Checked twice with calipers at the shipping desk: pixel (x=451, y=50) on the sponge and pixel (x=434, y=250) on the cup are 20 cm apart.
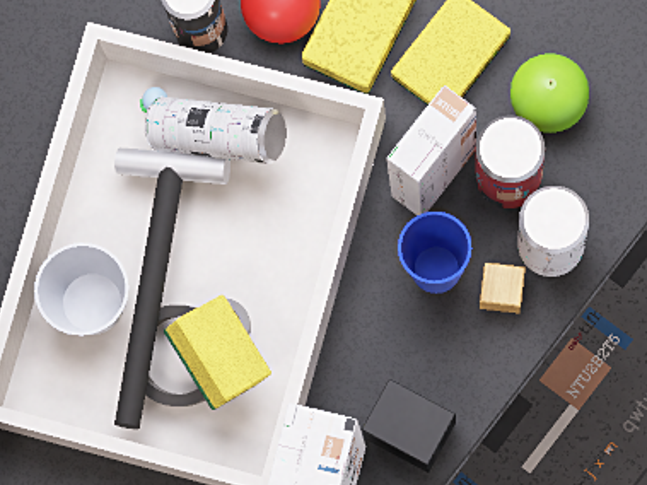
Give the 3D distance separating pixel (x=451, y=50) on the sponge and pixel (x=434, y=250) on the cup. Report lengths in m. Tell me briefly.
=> Straight line: 0.2 m.
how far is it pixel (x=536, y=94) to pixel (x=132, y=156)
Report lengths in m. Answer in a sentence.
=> I get 0.4 m.
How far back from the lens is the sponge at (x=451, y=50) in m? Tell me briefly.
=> Depth: 2.67 m.
